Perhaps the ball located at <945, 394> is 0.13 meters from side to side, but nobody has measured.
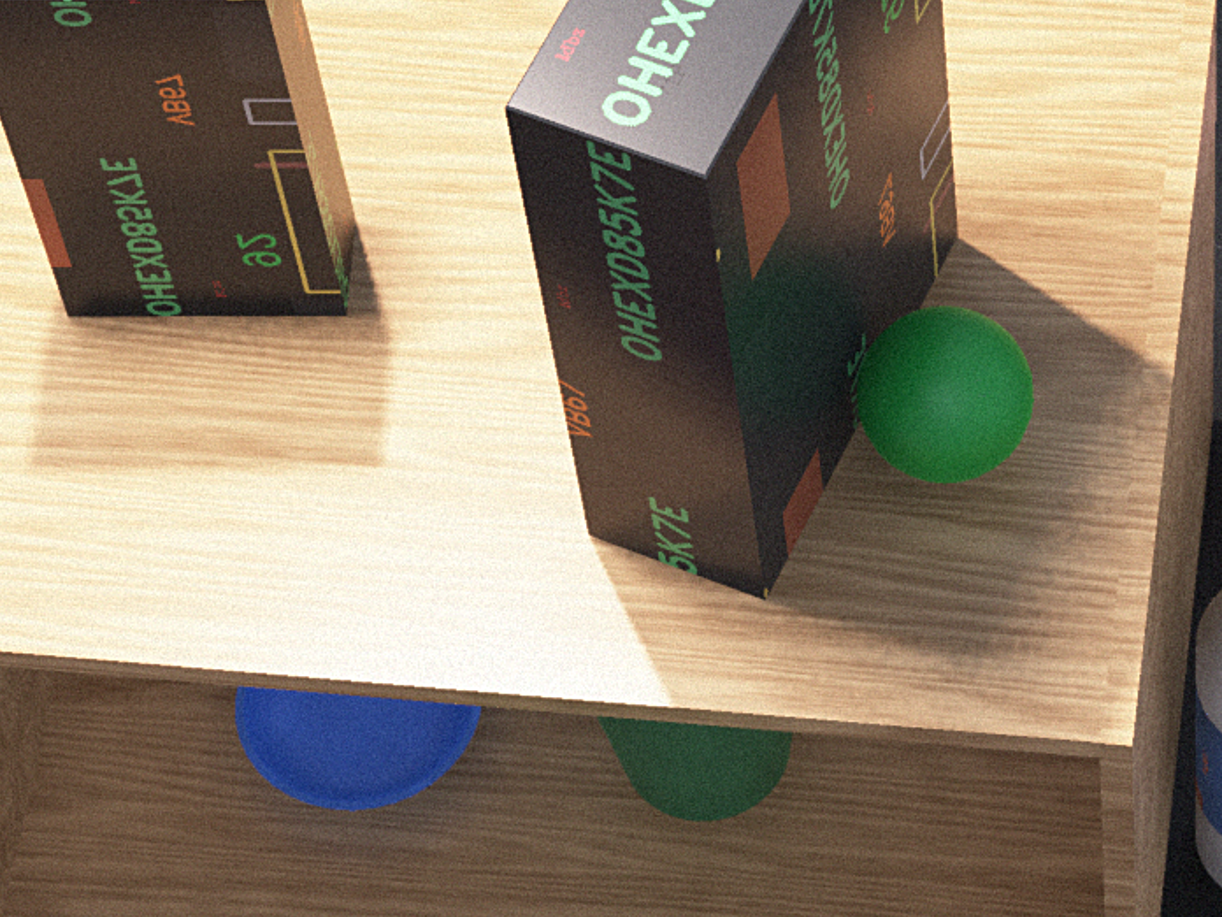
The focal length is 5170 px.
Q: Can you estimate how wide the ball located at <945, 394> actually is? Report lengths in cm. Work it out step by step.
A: Distance ≈ 158.3 cm
Edge pixels: (857, 394), (1033, 394)
Apparent size = 1033 - 857 = 176 px
True size = distance · apparent size / focal length = 158.3 · 176 / 5170 = 5.4 cm
